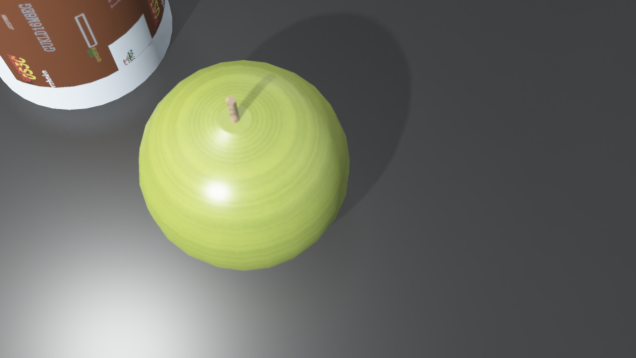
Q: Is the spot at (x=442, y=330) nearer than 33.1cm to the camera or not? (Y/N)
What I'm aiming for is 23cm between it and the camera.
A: Y
